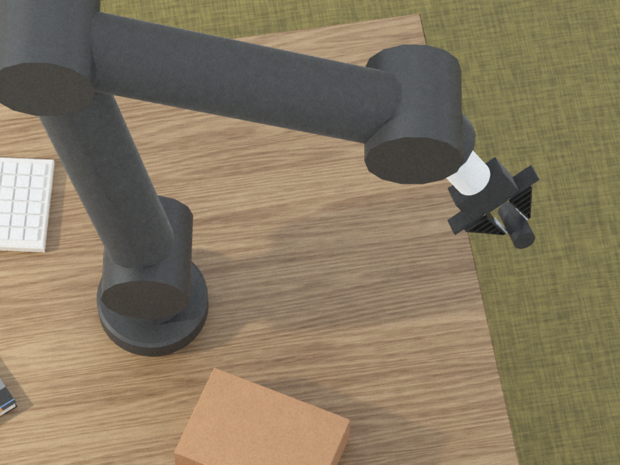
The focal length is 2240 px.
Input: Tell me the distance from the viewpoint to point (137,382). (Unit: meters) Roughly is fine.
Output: 2.8 m
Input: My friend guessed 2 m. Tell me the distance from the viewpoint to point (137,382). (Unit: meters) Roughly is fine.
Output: 2.8 m
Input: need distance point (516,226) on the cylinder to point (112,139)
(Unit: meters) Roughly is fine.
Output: 0.5 m
